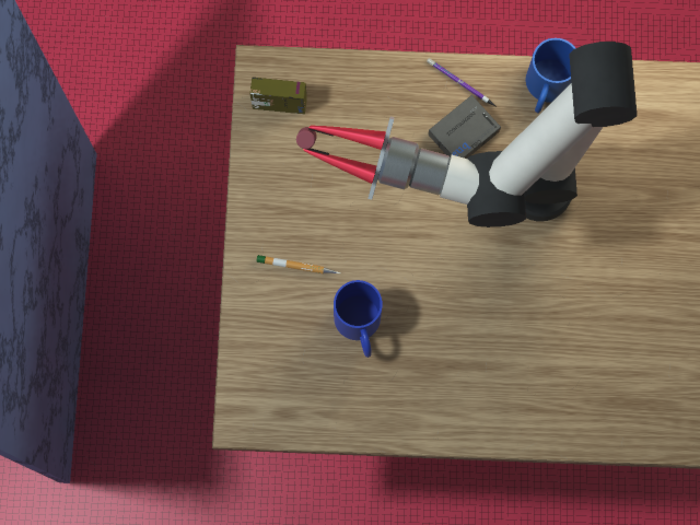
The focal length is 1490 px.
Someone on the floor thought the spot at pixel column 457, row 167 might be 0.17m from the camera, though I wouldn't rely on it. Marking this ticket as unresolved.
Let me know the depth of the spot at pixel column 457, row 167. About 2.01m.
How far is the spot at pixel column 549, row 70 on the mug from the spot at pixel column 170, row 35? About 1.01m.
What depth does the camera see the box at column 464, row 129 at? About 2.33m.
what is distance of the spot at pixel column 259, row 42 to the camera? About 3.09m.
